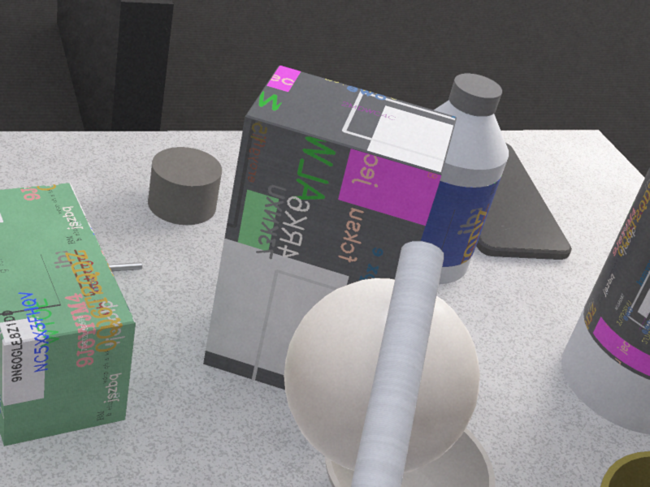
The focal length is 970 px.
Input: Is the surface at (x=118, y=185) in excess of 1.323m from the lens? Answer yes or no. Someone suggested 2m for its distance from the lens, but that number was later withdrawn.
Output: No.
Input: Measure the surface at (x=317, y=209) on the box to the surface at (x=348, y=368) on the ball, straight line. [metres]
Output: Approximately 0.219m.
